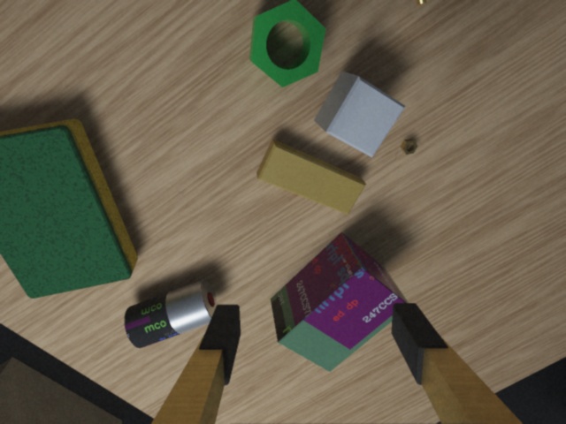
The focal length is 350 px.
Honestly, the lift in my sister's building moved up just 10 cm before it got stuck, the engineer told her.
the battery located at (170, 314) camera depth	25 cm
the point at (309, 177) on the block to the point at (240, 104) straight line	6.5 cm
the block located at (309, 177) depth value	23.3 cm
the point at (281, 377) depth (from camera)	34.2 cm
